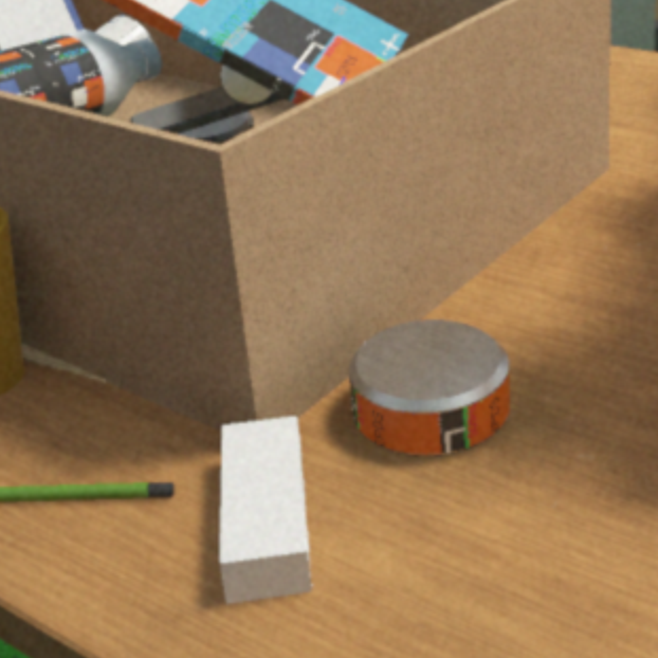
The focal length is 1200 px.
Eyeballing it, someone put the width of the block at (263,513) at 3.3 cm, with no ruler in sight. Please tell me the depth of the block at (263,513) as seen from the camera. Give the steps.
Actual span: about 3.8 cm
Endpoints: (220, 513), (303, 506)
Span in pixels = sqrt((303 - 220)^2 + (513 - 506)^2) = 83 px
Distance = focal length * actual span / span in pixels = 1200 * 3.8 / 83 = 54.9 cm
